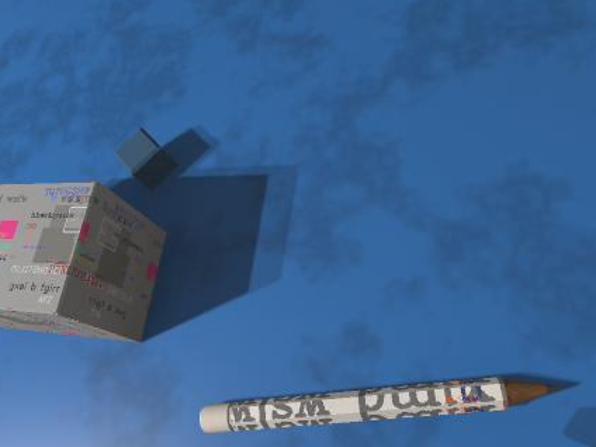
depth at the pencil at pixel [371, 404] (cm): 17.4
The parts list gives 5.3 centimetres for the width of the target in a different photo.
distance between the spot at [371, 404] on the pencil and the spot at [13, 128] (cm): 27.7
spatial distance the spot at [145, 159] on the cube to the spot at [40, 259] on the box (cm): 7.4
